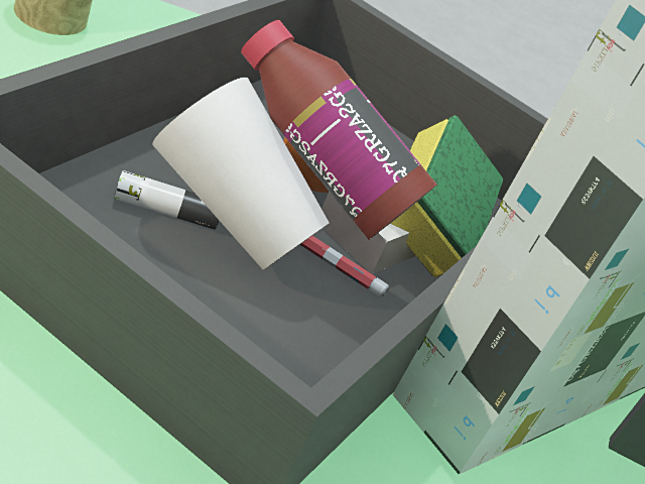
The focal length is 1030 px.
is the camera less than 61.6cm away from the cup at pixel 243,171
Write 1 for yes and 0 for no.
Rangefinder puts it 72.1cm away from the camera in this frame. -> 0
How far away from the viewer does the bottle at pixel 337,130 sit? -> Depth: 72.1cm.
